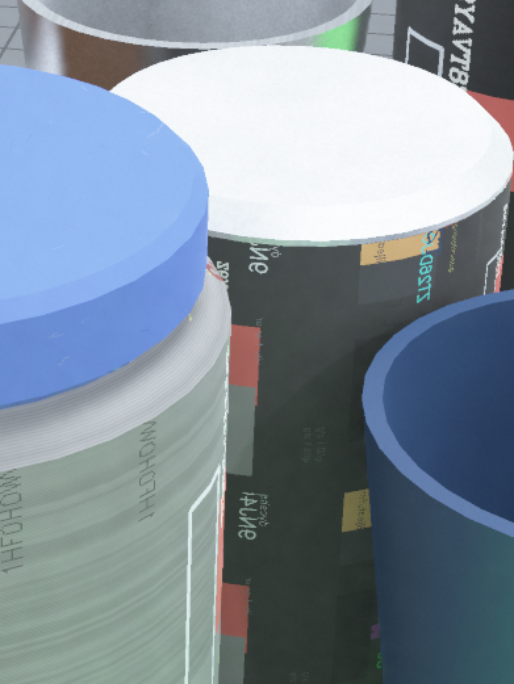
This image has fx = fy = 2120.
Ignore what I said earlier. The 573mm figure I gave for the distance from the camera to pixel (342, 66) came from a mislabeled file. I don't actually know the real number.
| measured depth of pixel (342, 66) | 379mm |
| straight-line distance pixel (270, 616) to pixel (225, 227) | 74mm |
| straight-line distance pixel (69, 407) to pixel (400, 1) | 276mm |
